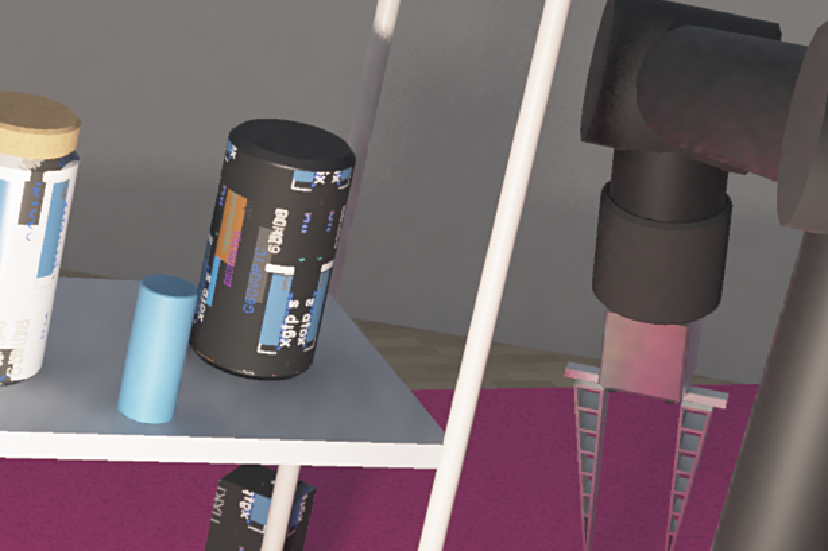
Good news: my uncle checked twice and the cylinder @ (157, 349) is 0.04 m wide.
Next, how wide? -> 0.04 m.
